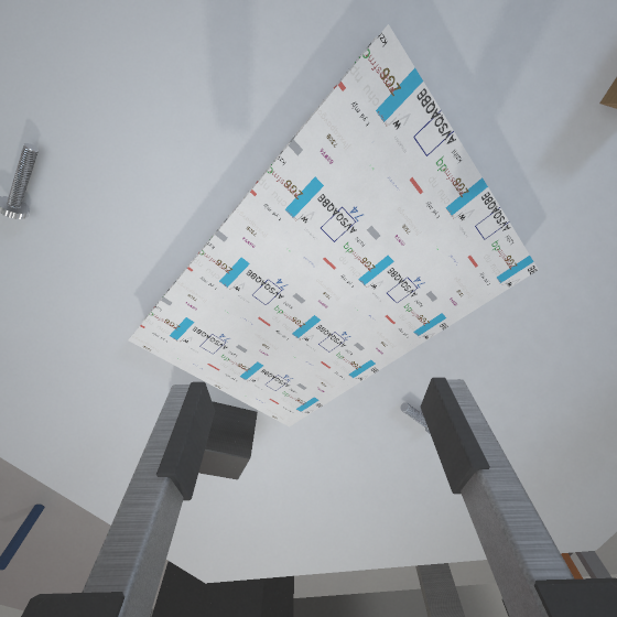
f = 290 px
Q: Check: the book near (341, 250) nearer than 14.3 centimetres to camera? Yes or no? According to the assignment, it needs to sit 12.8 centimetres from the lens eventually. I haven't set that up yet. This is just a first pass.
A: No
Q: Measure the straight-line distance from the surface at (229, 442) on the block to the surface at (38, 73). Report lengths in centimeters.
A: 27.2 centimetres
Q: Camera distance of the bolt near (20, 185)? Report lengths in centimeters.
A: 16 centimetres
